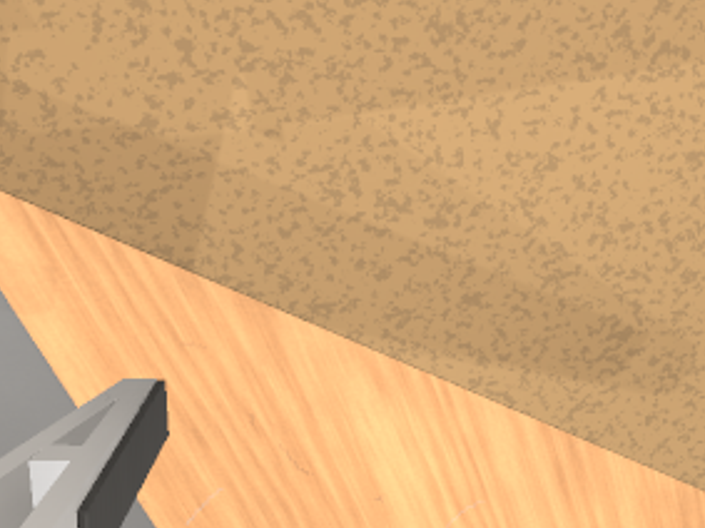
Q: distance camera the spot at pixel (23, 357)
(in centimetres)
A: 17 centimeters
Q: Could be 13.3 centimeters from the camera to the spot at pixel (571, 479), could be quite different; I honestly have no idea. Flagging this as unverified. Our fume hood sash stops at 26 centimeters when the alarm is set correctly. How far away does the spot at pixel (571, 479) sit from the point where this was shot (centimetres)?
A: 20.4 centimeters
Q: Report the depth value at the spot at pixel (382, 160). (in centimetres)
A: 11.4 centimeters
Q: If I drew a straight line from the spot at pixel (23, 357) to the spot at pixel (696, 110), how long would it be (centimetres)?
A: 11.8 centimeters
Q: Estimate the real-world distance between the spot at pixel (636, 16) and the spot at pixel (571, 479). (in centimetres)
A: 12.3 centimeters
